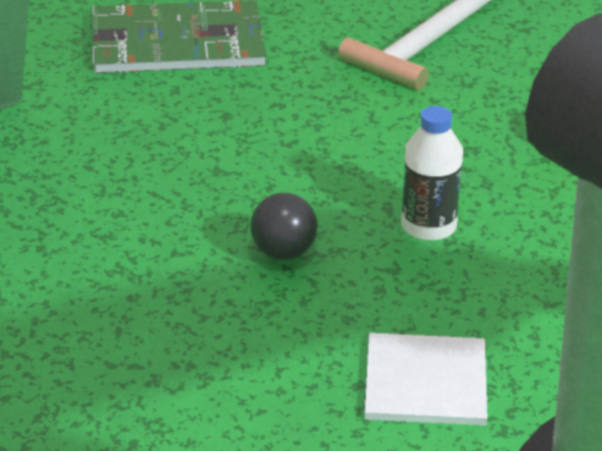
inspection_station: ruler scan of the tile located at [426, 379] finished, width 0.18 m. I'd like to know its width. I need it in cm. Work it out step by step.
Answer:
Physical span ≈ 18.0 cm, as given
There's nothing to calculate: the width is 18.0 cm.
